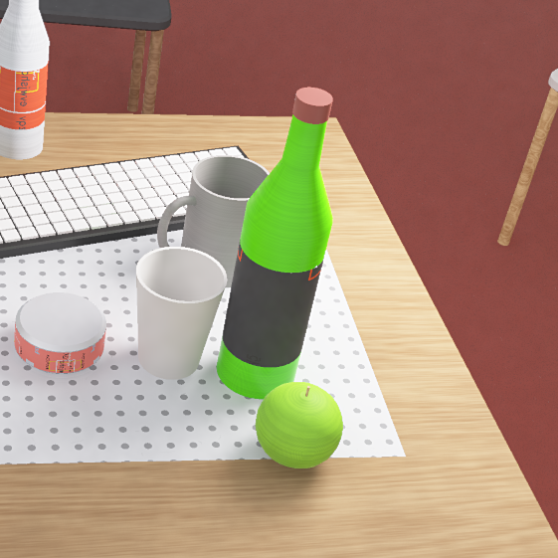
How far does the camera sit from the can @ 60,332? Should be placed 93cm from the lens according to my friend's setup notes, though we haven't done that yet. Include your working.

True span ≈ 8.2 cm
Opposite edges: (15, 333), (104, 333)
Span in the image = 104 - 15 = 89 px
Focal length ≈ 1200 px
Distance from the camera = focal length × true span / span in the image = 1200 × 8.2 / 89 = 110.6 cm
